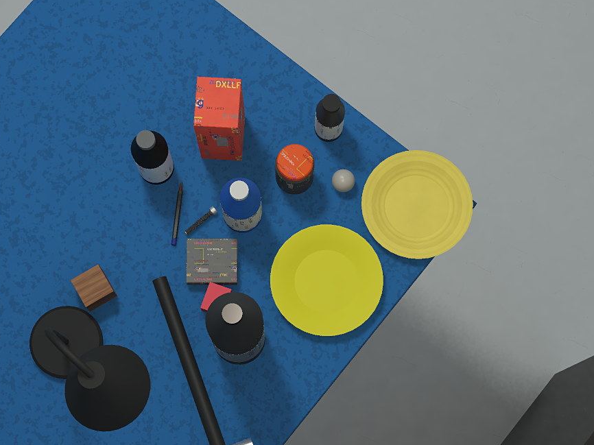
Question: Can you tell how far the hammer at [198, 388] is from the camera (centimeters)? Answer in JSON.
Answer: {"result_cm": 223}

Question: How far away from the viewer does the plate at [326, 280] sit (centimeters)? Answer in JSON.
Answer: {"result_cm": 229}

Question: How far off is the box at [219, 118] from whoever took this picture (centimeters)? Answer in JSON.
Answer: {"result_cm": 214}

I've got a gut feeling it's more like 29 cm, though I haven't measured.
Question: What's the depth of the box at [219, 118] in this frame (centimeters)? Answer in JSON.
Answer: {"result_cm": 214}

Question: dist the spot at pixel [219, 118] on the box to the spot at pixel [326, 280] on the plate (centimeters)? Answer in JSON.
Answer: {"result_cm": 35}

